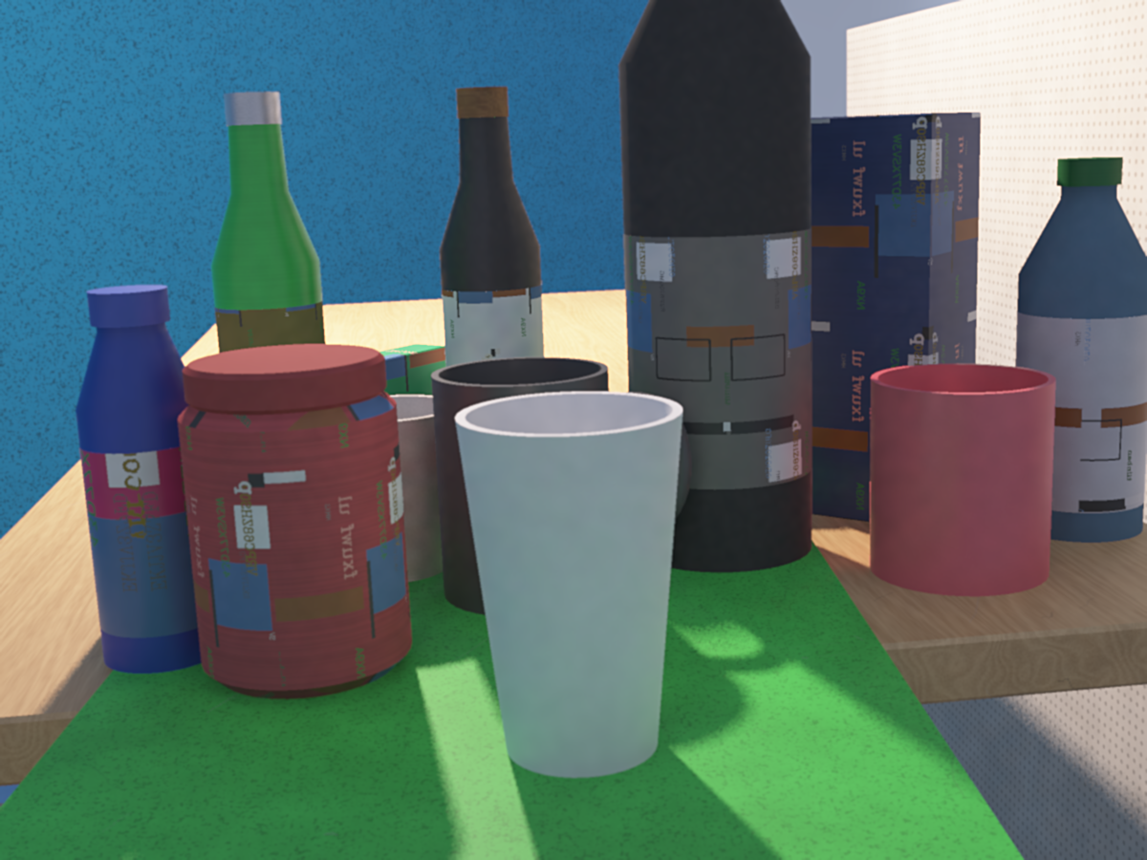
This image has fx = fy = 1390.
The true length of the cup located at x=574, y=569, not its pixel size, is 129 millimetres.
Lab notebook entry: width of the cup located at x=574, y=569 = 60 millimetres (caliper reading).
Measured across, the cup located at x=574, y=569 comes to 60 millimetres.
